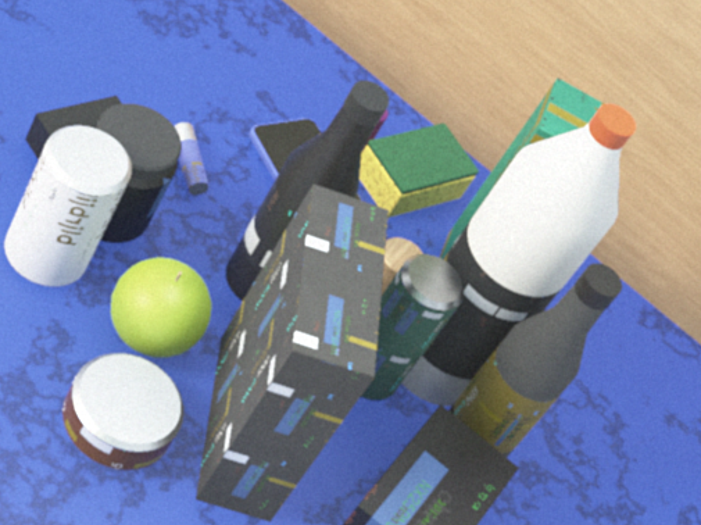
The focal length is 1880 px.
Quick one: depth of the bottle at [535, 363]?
4.6 ft
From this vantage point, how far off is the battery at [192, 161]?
5.2 ft
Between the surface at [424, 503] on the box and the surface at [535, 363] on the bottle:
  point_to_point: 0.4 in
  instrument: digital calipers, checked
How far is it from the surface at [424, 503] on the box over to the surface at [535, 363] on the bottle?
It looks closer to 0.4 ft, so I'd double-check that 0.4 in.
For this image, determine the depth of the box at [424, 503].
4.5 ft
